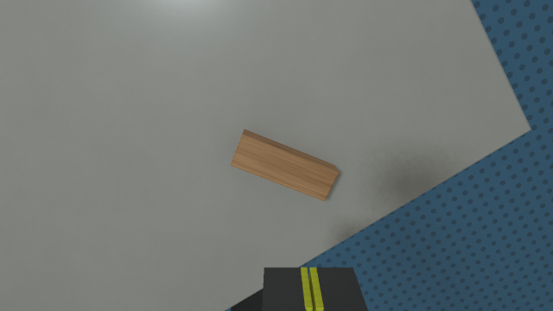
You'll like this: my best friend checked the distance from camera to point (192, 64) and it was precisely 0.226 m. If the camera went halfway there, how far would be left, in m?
0.113
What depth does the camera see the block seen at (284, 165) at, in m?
0.23
